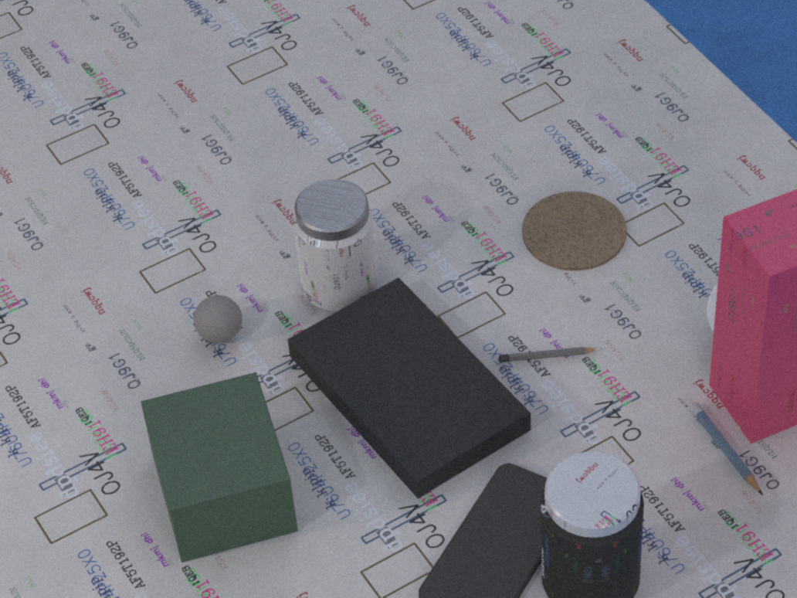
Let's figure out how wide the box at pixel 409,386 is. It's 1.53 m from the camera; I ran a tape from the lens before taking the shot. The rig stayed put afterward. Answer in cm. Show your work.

Distance ~ 153.0 cm (given)
Edge pixels: (357, 430), (459, 340)
Apparent span = sqrt((459 - 357)**2 + (430 - 340)**2) = 136 px
Focal length ~ 2200 px
Physical span = distance * apparent span / focal length = 153.0 * 136 / 2200 = 9.5 cm
